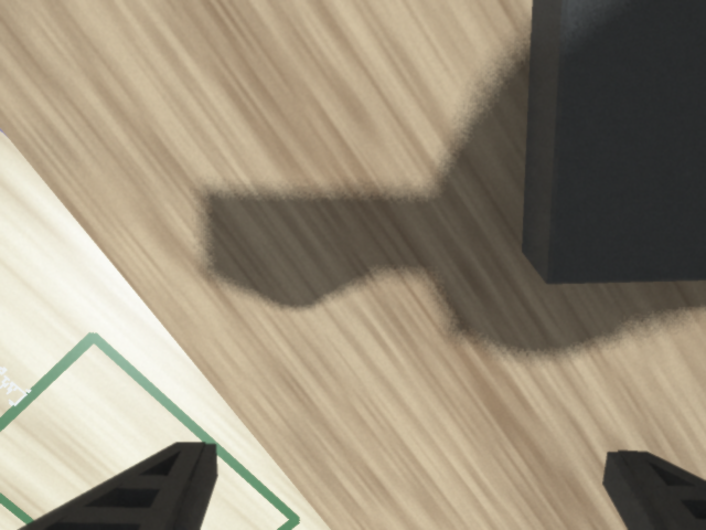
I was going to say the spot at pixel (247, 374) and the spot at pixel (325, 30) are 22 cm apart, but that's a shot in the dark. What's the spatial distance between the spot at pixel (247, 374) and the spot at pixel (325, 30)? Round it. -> about 8 cm
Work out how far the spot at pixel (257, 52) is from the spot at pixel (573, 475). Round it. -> about 13 cm
